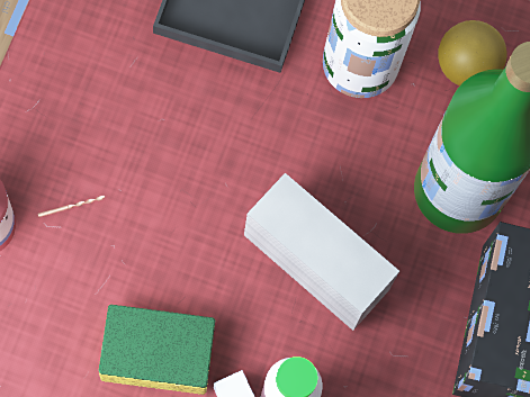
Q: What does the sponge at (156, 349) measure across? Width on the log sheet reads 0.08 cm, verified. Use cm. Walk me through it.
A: 0.08 cm can't be right, so I'll go by the picture.
Depth ~ 130.7 cm
Edge pixels: (102, 342), (209, 356)
Span in the image = sqrt((209 - 102)**2 + (356 - 342)**2) = 108 px
Focal length ~ 1670 px
True span = depth * span in the image / focal length = 130.7 * 108 / 1670 = 8.5 cm
